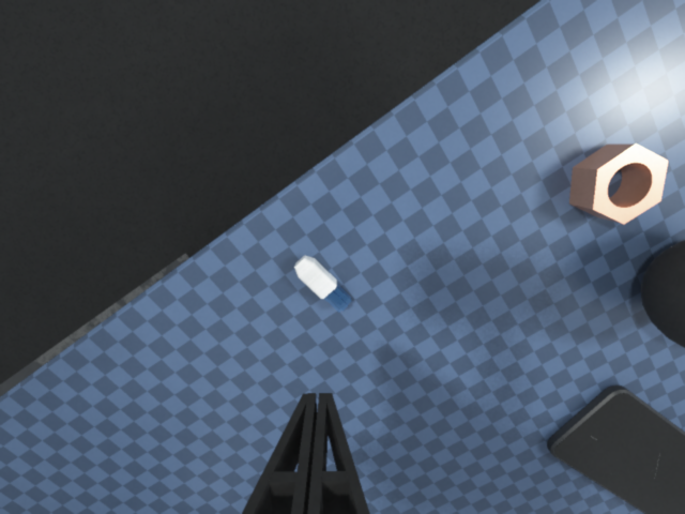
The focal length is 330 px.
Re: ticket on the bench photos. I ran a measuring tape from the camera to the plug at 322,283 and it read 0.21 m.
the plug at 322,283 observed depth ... 0.21 m
